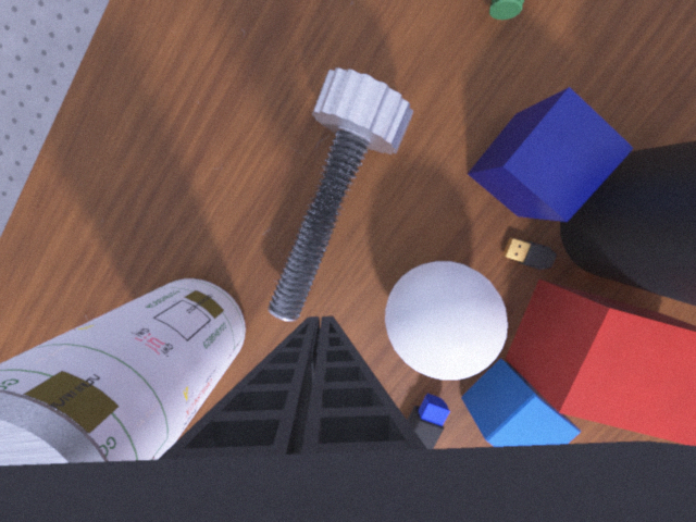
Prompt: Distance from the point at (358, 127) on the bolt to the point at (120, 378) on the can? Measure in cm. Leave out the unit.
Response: 13.7

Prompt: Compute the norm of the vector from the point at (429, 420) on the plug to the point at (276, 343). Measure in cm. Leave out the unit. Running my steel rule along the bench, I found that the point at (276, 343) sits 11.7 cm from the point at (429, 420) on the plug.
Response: 11.7

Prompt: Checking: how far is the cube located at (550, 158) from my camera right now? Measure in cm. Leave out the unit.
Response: 14

